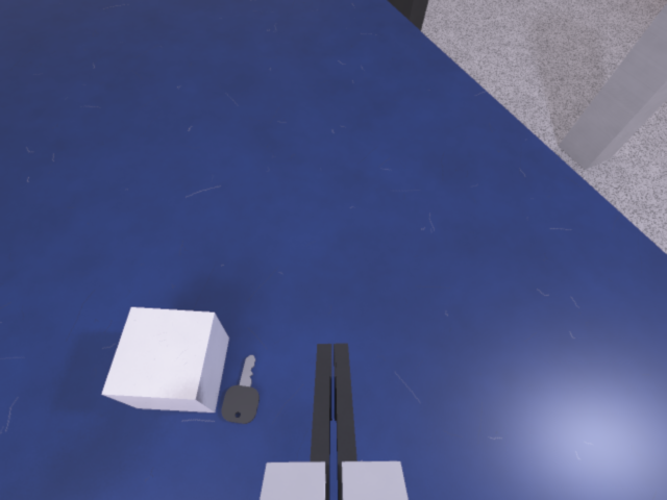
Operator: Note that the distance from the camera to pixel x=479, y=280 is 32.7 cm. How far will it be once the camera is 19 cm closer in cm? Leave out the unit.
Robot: 13.7
